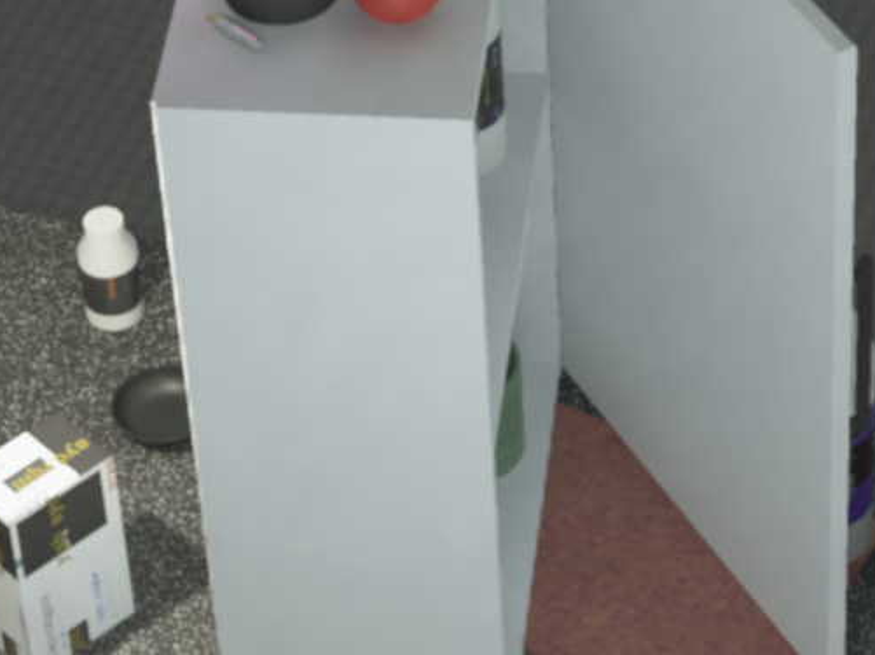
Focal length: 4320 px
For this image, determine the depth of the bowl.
approximately 3.34 m
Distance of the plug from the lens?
approximately 2.72 m
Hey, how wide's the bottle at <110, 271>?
approximately 0.05 m
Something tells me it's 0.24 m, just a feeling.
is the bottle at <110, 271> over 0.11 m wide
no
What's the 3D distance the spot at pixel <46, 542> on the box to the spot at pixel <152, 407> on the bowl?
approximately 0.28 m
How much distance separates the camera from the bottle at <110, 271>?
approximately 3.37 m
